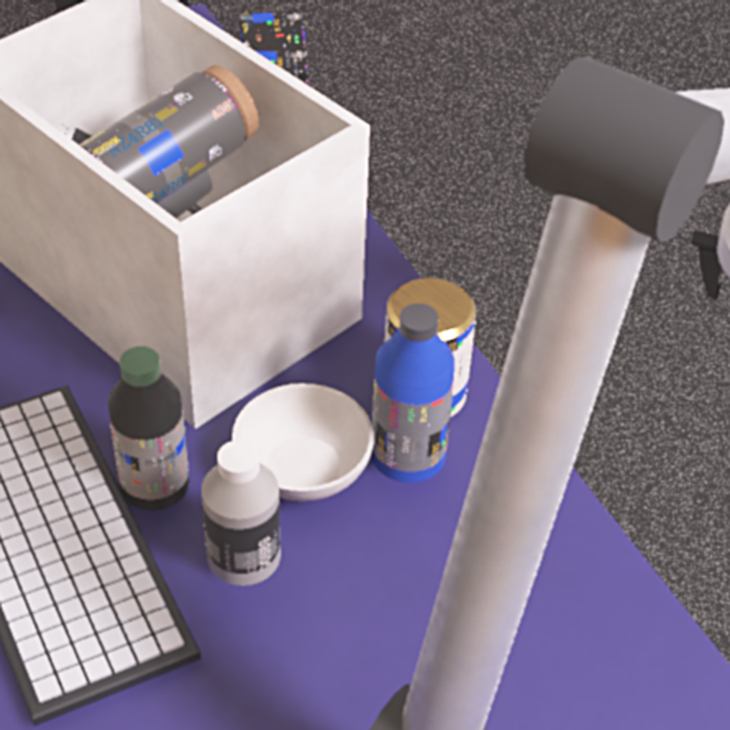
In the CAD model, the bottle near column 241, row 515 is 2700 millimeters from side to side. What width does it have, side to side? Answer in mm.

I think there's been a mix-up: it looks like 55 millimeters, not 2700 millimeters.

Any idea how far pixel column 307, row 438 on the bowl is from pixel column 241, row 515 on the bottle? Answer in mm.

175 millimeters or so.

